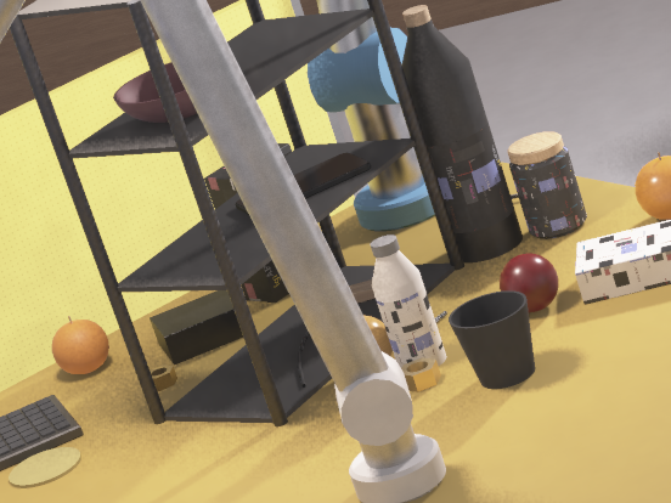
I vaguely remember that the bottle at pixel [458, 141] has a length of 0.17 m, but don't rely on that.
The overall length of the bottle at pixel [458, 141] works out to 0.32 m.
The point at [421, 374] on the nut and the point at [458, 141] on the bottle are 0.37 m apart.
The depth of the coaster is 3.03 m.
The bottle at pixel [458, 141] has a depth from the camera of 3.15 m.
